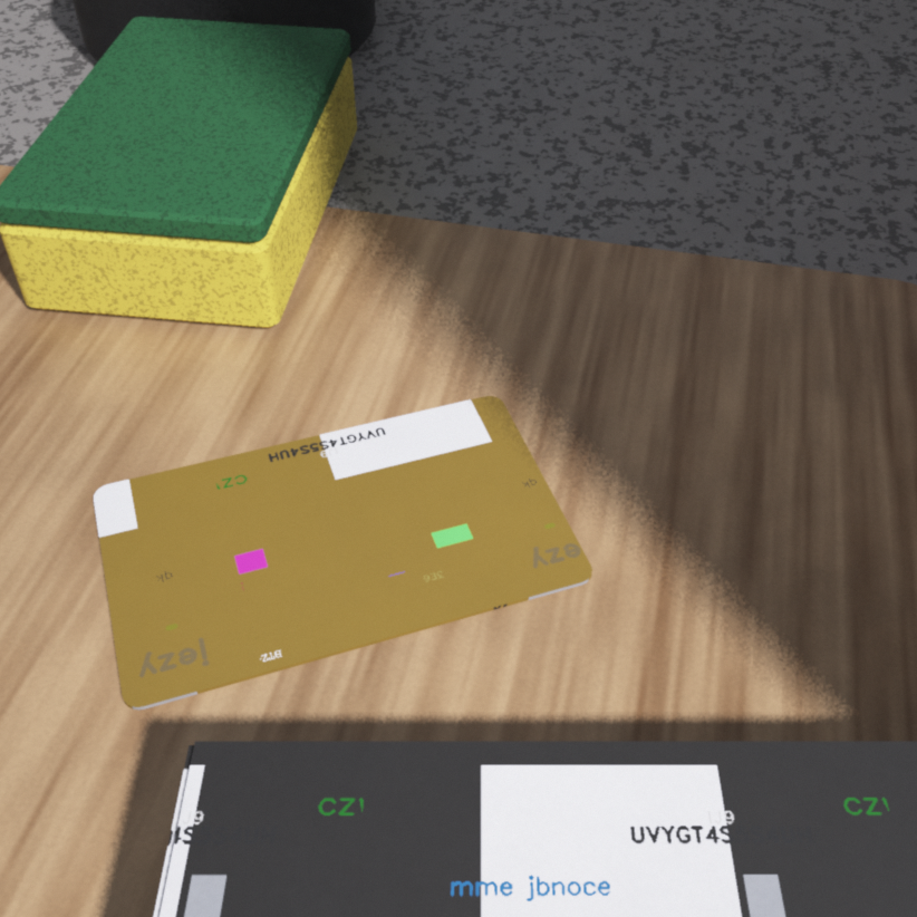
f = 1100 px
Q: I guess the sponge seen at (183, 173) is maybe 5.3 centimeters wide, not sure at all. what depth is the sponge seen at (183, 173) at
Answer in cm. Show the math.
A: Real size ≈ 7.5 cm
Endpoints: (24, 155), (335, 181)
Apparent size = √((335 − 24)² + (181 − 155)²) = 312 px
Distance = focal length × real size / apparent size = 1100 × 7.5 / 312 = 26.4 cm
